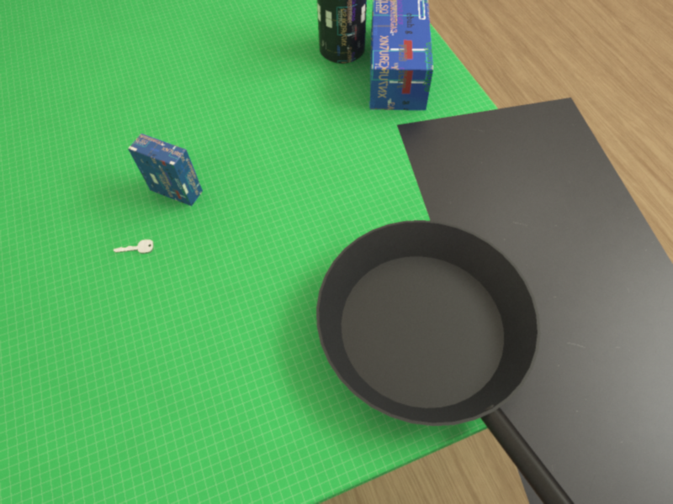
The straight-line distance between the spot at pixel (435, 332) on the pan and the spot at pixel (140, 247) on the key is 38 cm.
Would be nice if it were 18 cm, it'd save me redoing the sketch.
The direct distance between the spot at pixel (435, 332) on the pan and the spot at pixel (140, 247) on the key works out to 38 cm.
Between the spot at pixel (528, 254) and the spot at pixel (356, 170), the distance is 25.3 cm.
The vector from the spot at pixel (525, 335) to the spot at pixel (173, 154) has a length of 45.7 cm.
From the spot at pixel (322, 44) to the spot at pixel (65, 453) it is 65.6 cm.
